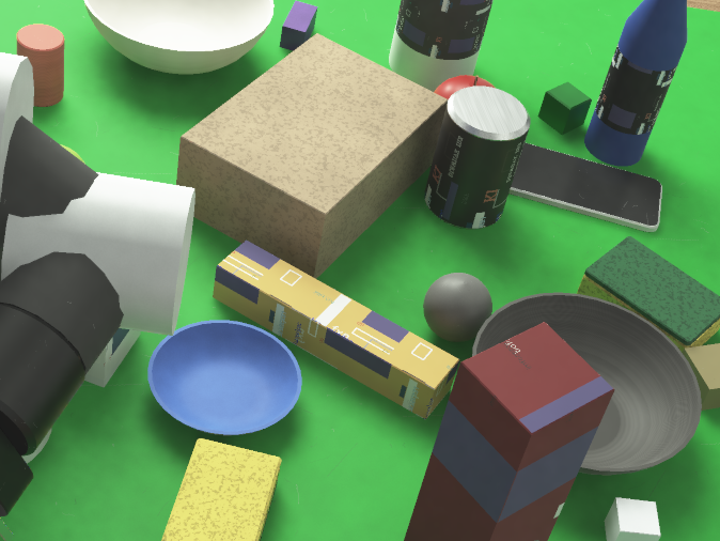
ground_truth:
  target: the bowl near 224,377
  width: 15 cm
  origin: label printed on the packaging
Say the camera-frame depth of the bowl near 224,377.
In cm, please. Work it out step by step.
Physical span: about 15.0 cm (given)
Opposite edges: (149, 377), (300, 377)
Apparent span = 300 - 149 = 151 px
Focal length: about 1360 px
Distance from the camera = focal length * physical span / apparent span = 1360 * 15.0 / 151 = 135.1 cm
